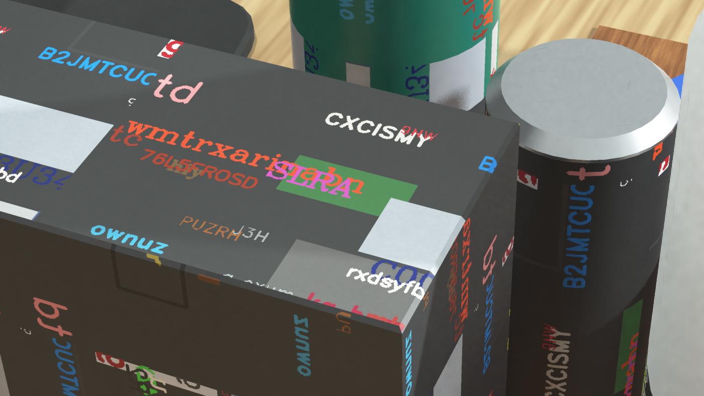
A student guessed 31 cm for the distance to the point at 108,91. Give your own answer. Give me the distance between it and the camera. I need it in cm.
31.5
